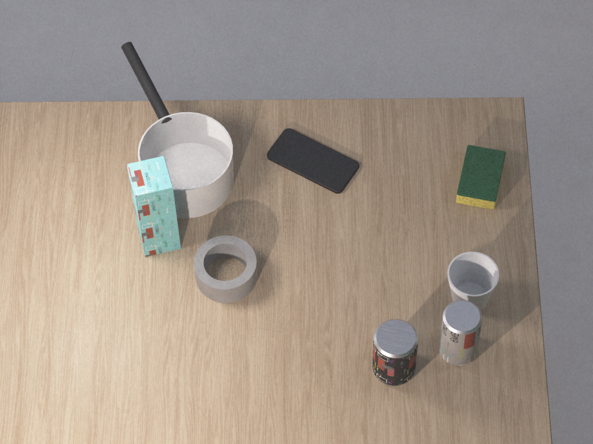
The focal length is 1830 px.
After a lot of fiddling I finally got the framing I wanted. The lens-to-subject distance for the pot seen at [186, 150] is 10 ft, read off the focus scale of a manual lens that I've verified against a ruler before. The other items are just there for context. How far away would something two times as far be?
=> 20 ft
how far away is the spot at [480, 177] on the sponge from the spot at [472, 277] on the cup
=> 0.6 ft
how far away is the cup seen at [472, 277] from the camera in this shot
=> 9.5 ft
